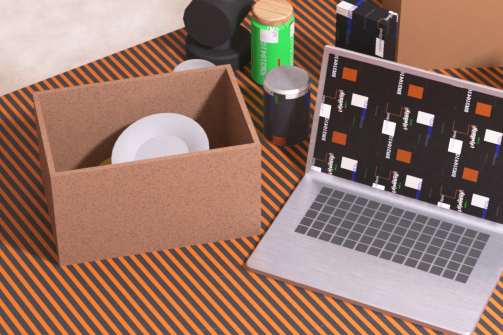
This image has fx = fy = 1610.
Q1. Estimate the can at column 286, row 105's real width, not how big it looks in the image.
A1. About 0.07 metres.

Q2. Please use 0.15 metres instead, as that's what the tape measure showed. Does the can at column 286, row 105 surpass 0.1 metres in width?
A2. Yes.

